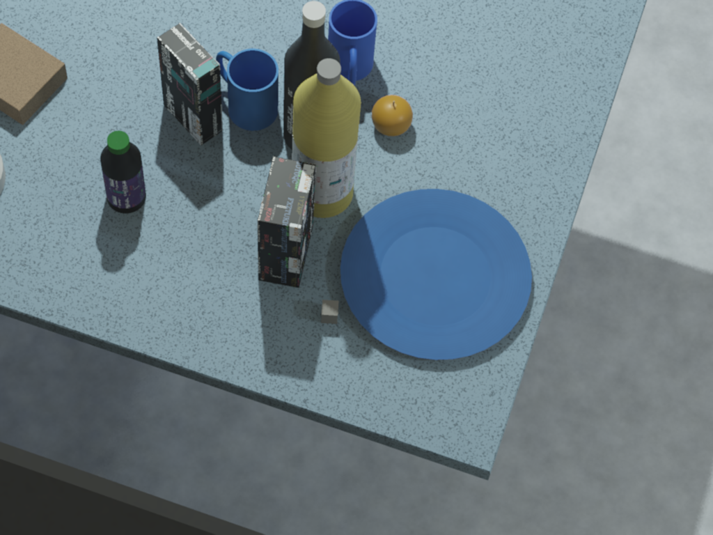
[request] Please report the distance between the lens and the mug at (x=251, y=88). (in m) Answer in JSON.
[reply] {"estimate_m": 2.52}
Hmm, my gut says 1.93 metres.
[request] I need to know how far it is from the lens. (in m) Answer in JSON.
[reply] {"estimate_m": 2.52}
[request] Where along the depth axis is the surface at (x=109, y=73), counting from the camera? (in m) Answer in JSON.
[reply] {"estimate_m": 2.53}
